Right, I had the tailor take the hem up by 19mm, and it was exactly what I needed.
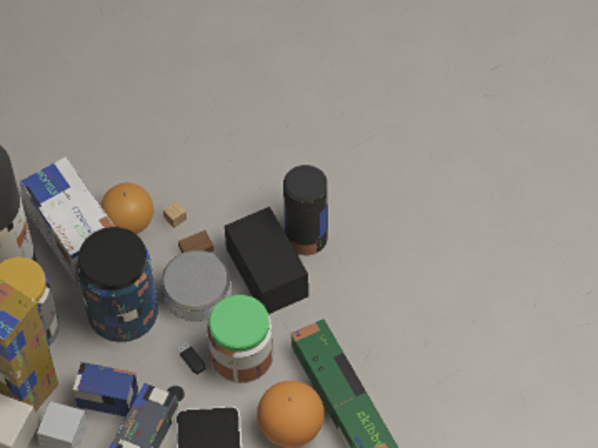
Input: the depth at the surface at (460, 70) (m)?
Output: 2.62 m or so.
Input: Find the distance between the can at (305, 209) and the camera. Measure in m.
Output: Roughly 2.38 m.
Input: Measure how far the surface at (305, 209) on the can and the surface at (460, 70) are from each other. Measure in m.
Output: 0.36 m or so.
